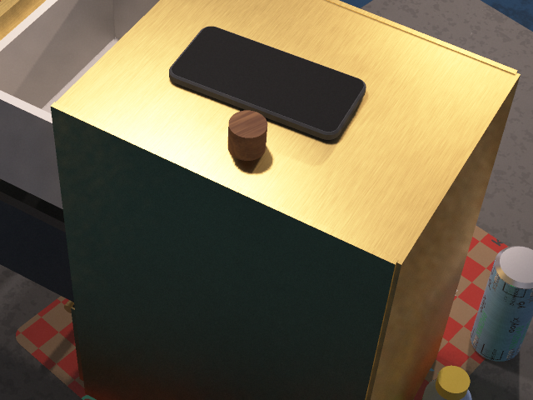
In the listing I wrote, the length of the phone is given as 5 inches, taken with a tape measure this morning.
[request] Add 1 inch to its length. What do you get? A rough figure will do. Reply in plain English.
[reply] It works out to 6 inches.
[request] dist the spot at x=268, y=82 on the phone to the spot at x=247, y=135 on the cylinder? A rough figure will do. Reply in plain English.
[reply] 3 inches
